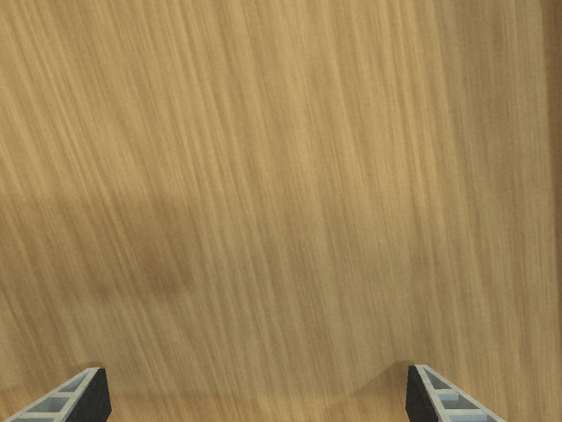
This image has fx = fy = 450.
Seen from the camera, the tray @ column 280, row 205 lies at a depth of 12 centimetres.
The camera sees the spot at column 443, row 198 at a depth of 12 centimetres.
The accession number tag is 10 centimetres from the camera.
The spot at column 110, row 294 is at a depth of 13 centimetres.
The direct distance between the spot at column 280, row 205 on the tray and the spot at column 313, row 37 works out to 4 centimetres.
